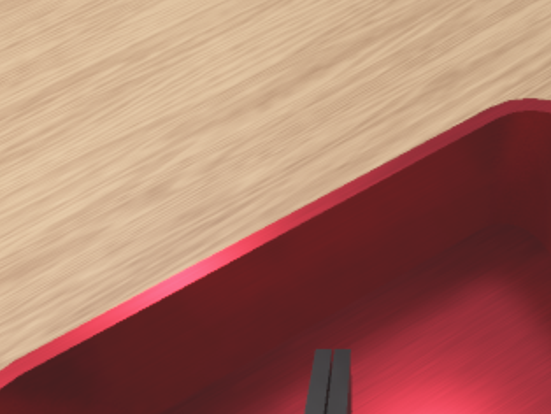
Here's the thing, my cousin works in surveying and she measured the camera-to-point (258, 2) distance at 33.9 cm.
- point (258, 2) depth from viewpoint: 33.9 cm
